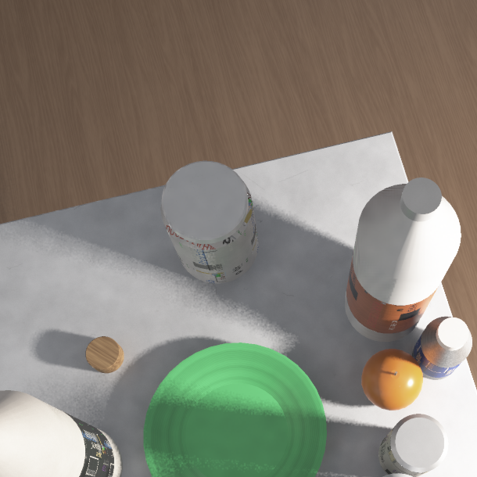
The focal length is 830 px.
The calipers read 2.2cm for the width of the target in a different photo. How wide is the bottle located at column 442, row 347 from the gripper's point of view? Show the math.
Distance from the camera ≈ 82.5 cm
Opposite edges: (424, 331), (459, 364)
Apparent size = √((459 − 424)² + (364 − 331)²) = 48 px
Actual size = distance from the camera × apparent size ÷ focal length = 82.5 × 48 ÷ 830 = 4.8 cm
